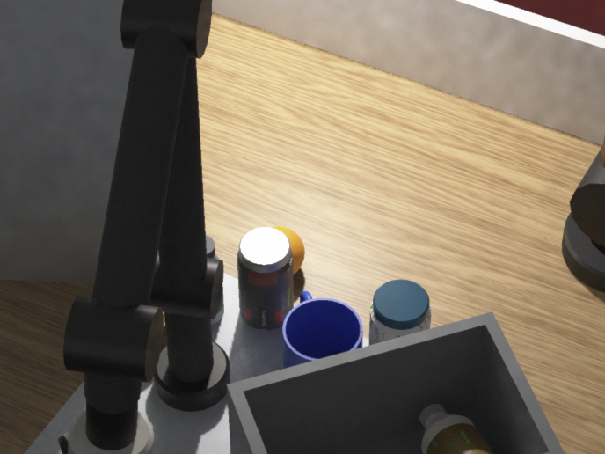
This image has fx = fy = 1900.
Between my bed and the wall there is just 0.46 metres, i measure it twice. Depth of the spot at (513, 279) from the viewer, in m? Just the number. 2.3
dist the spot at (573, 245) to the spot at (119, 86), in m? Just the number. 0.61
